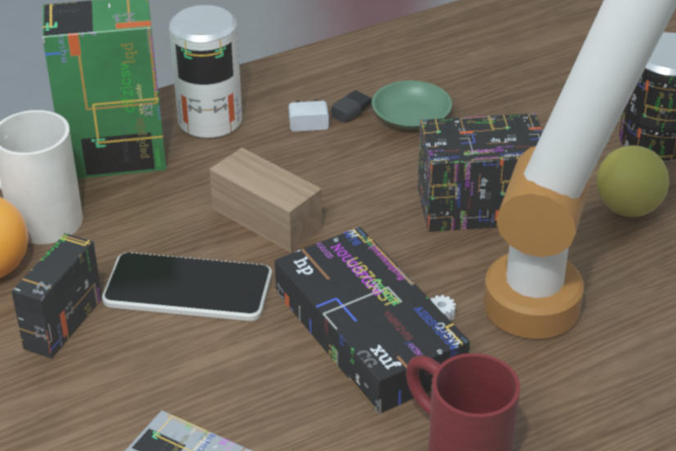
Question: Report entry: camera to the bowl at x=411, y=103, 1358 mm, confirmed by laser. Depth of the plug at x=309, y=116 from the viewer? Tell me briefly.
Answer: 1318 mm from the camera.

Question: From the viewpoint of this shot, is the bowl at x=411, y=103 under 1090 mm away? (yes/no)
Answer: no

